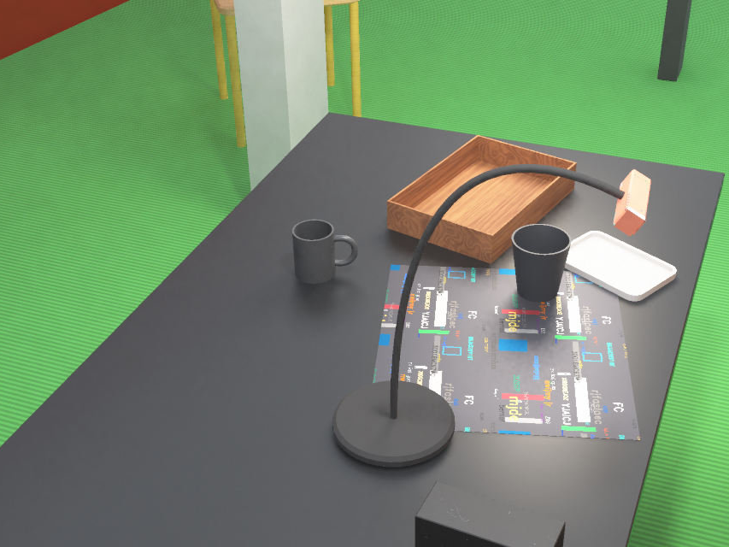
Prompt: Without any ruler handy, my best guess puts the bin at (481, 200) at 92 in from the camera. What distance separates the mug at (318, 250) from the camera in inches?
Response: 66.9 in

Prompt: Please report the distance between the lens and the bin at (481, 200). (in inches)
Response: 76.1 in

